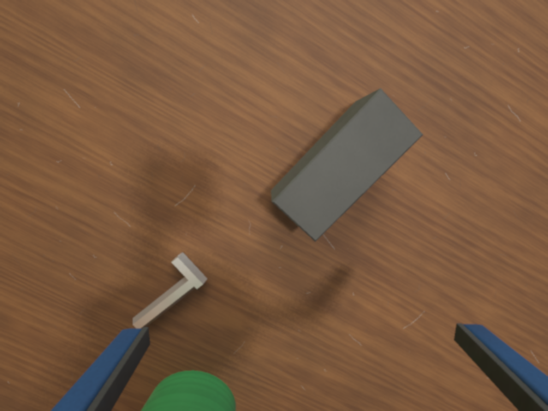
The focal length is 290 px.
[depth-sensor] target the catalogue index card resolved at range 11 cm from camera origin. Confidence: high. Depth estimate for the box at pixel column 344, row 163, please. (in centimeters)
About 12.9 cm.
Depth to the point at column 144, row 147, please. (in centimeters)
About 16.2 cm.
